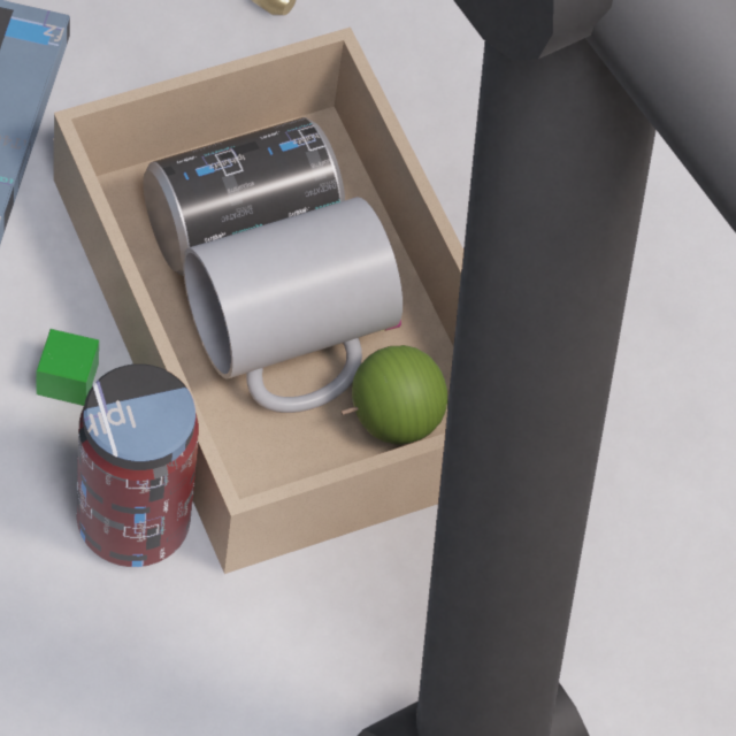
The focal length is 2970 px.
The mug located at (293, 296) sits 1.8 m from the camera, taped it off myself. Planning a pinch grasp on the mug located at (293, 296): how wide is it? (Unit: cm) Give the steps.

Distance from the camera ≈ 180.0 cm (as stated)
Edge pixels: (202, 342), (400, 283)
Span in pixels = √((400 - 202)² + (342 - 283)²) = 207 px
Actual span = distance from the camera · span in pixels / focal length = 180.0 · 207 / 2970 = 12.5 cm
